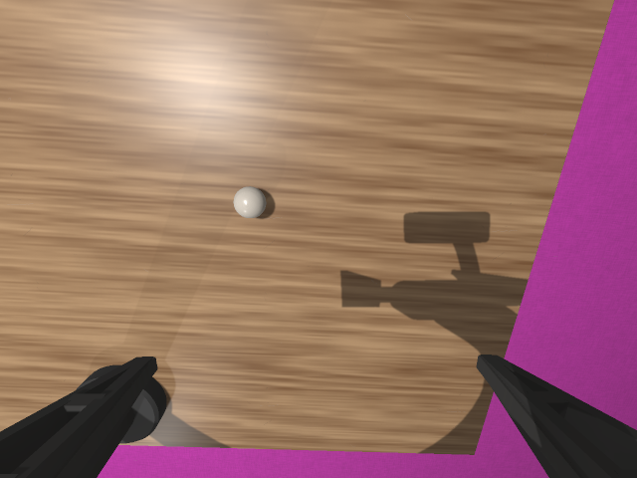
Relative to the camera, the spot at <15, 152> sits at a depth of 23.5 cm.
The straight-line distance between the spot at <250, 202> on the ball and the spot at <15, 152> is 20.4 cm.
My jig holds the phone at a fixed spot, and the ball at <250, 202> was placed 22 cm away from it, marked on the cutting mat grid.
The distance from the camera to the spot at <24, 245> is 25.4 cm.
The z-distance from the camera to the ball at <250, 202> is 22 cm.
